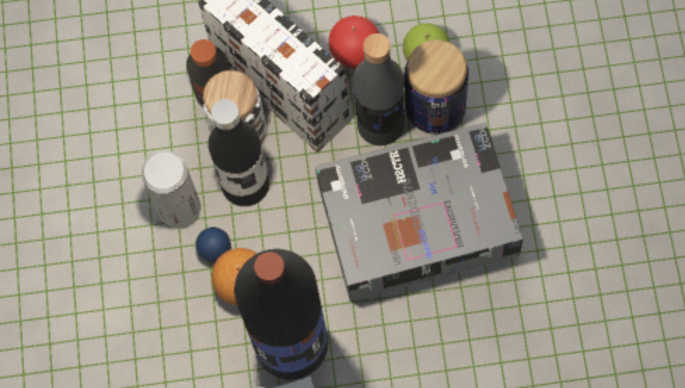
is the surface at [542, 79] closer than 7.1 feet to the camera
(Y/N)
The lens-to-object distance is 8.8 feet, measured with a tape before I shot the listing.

N

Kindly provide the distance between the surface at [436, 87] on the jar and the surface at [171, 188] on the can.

1.5 feet

